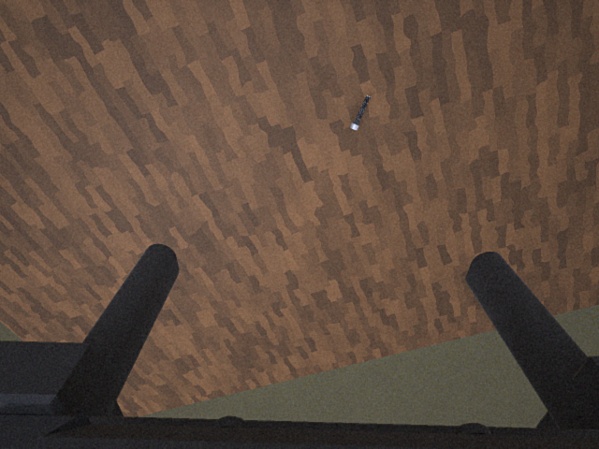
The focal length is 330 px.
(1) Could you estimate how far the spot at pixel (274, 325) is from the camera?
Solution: ~43.9 centimetres
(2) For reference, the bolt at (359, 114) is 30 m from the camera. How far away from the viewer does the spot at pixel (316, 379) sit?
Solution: ~195.9 centimetres
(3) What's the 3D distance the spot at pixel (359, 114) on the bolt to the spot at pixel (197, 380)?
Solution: ~44.1 centimetres
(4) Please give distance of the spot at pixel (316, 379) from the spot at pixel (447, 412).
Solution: ~90.9 centimetres
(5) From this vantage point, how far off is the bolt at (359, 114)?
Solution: About 29.9 centimetres, going by the photo. Is 30 m a typo?
